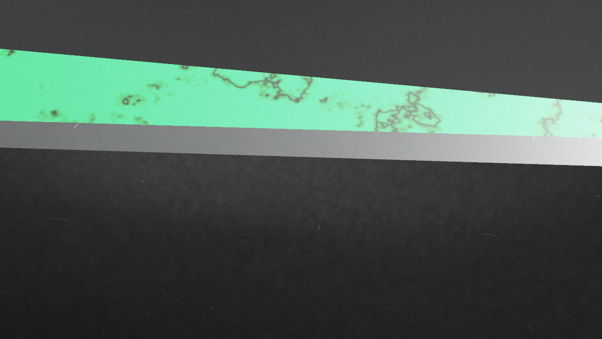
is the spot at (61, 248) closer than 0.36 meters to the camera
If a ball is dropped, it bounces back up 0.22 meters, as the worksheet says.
yep
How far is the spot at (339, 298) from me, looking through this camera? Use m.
0.253
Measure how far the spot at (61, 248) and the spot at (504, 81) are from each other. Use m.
1.299
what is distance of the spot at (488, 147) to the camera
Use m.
0.214
